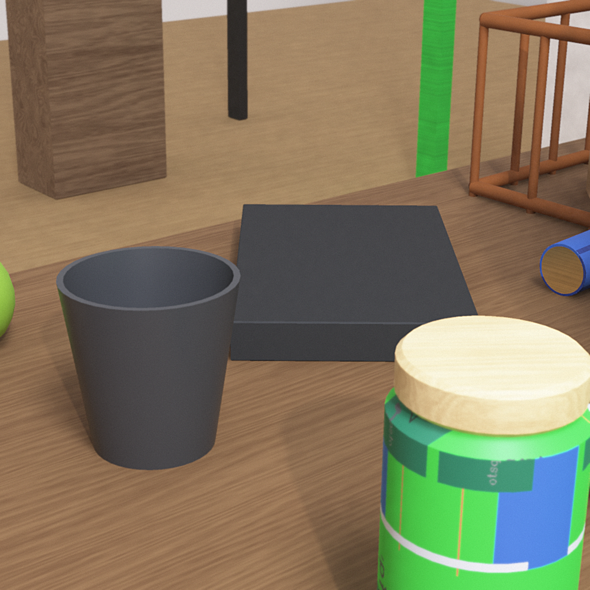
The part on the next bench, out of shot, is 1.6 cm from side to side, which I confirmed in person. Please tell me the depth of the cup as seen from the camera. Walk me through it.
Physical size ≈ 6.9 cm
Edges: (76, 373), (230, 338)
Size in pixels = √((230 - 76)² + (373 - 338)²) = 158 px
Focal length ≈ 1250 px
Depth = focal length × physical size / size in pixels = 1250 × 6.9 / 158 = 54.6 cm
